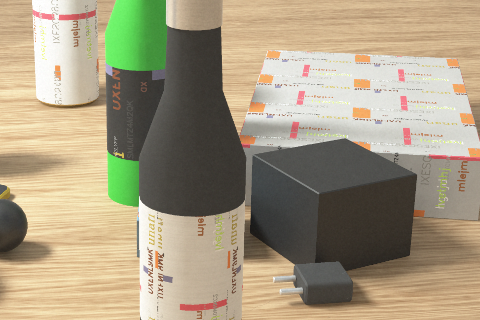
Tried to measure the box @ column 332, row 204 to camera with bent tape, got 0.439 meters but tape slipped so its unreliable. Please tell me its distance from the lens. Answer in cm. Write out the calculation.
Actual size ≈ 12.2 cm
Edge pixels: (251, 196), (413, 210)
Apparent size = √((413 − 251)² + (210 − 196)²) = 163 px
Focal length ≈ 1120 px
Distance from the camera = focal length × actual size ÷ apparent size = 1120 × 12.2 ÷ 163 = 83.8 cm
